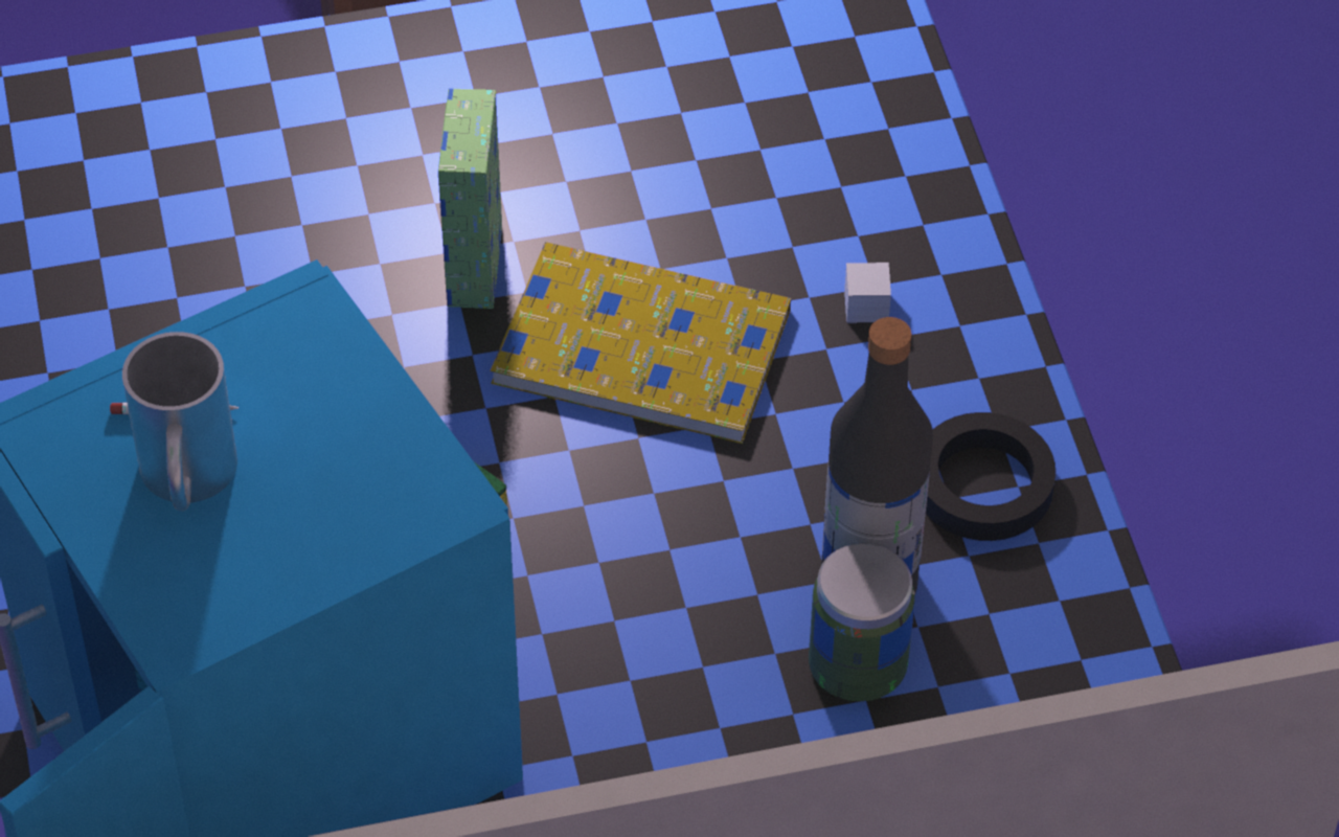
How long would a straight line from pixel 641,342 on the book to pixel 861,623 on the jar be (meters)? 0.4 m
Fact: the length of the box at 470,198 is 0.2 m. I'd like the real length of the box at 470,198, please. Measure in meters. 0.2 m
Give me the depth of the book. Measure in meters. 3.1 m
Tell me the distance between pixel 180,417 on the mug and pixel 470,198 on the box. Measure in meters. 0.6 m
